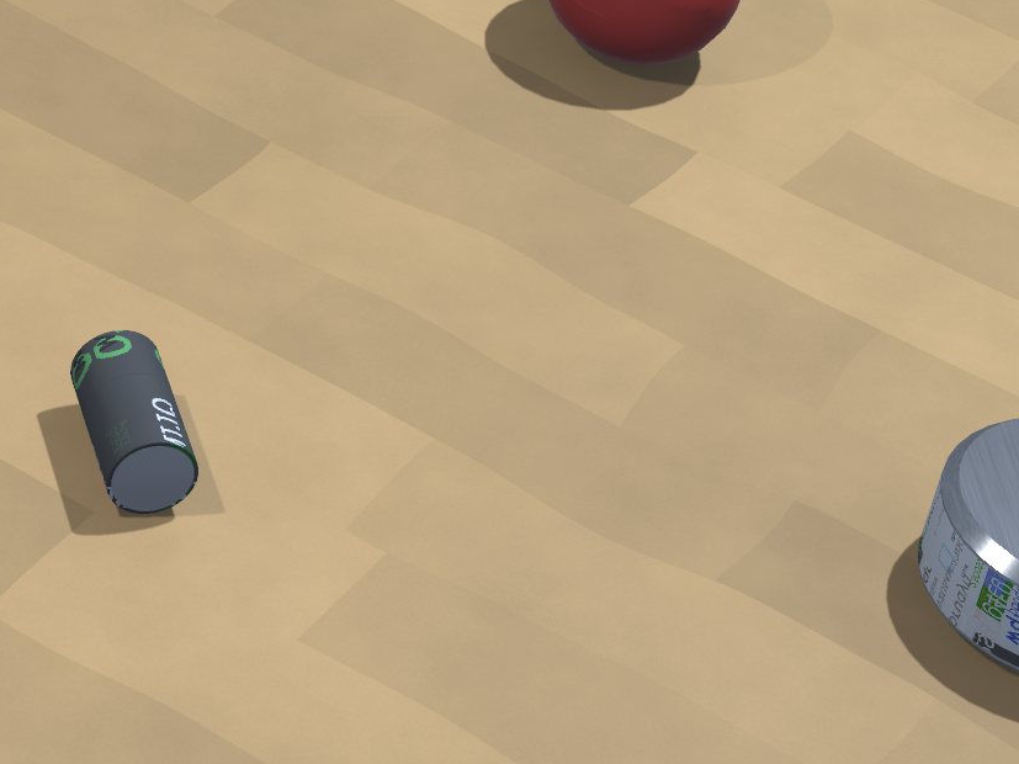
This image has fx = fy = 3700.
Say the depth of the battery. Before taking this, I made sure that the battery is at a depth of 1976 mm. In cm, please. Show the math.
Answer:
Depth ≈ 197.6 cm (given)
So the depth is 197.6 cm.
